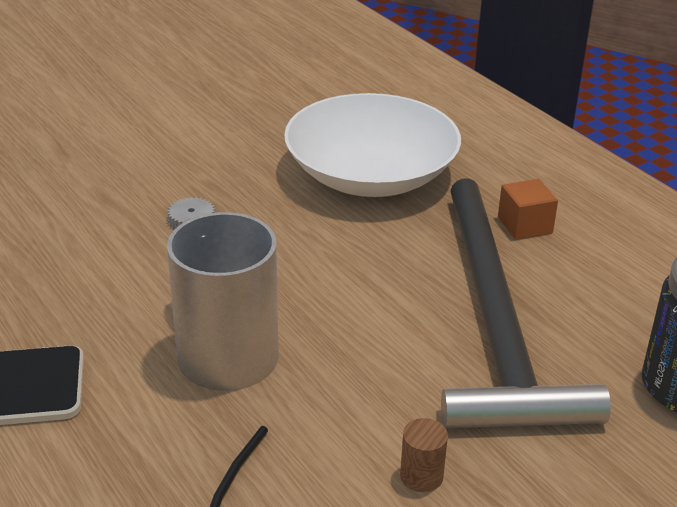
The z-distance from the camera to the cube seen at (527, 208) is 90.8 centimeters.
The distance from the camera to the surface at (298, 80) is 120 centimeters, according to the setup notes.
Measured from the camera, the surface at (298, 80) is 120 centimeters away.
